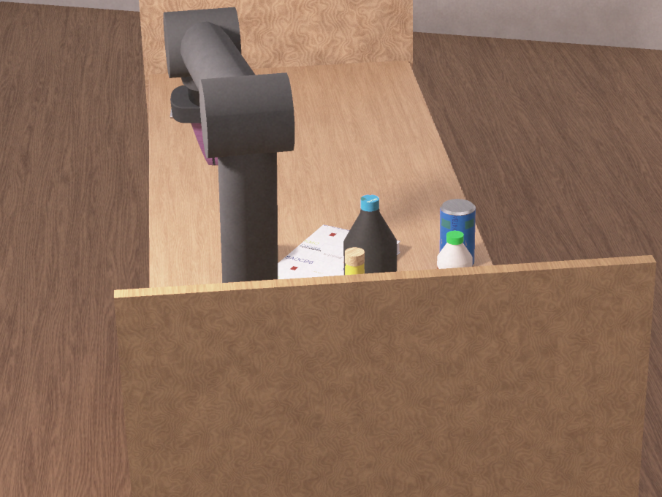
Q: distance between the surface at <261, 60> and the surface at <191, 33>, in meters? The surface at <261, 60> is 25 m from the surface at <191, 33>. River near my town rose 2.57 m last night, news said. Roughly 1.49 m. The 25 m figure must have the wrong number or unit.
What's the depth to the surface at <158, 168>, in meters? 3.51 m
